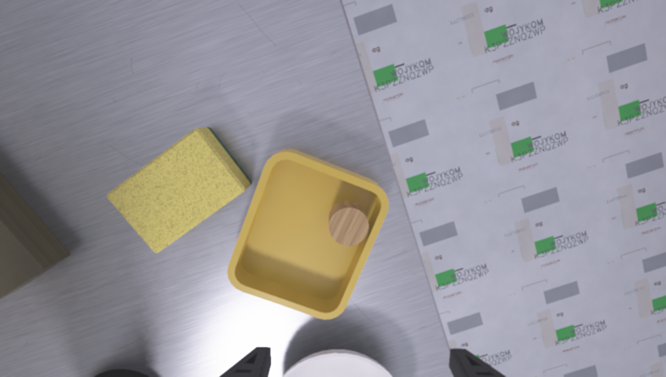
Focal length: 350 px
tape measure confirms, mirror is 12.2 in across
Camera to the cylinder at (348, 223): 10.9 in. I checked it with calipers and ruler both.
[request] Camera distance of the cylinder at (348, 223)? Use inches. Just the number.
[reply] 10.9
